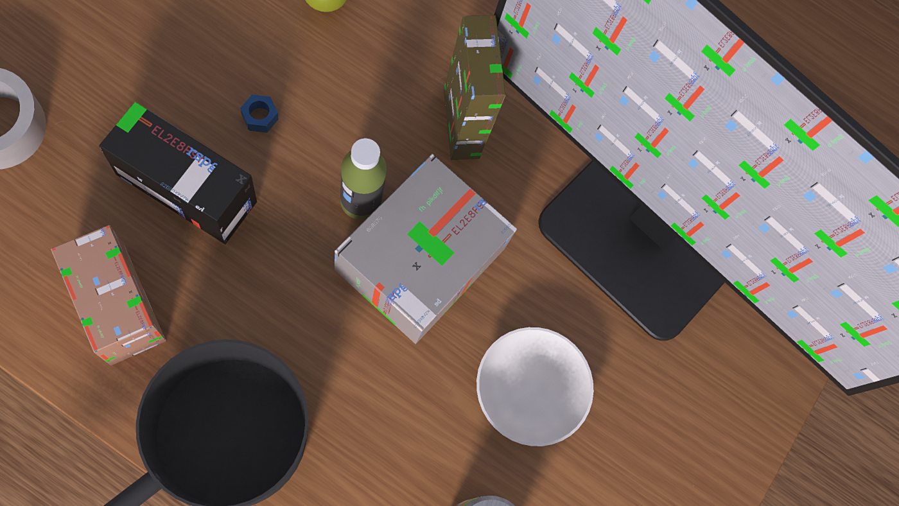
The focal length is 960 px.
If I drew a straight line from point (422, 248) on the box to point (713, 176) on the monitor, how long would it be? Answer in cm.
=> About 31.6 cm.
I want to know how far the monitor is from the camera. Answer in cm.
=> About 95.4 cm.
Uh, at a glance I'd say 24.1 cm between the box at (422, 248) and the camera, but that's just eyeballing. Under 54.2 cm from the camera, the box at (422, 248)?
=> No.
